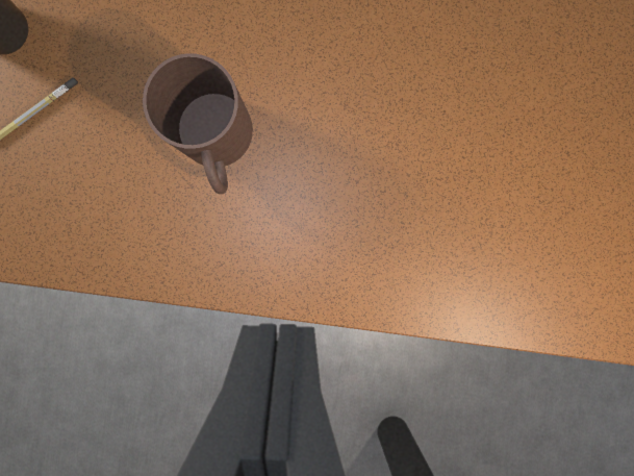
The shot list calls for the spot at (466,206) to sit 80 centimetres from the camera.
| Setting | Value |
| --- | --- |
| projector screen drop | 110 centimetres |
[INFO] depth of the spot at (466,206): 41 centimetres
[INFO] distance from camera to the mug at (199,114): 40 centimetres
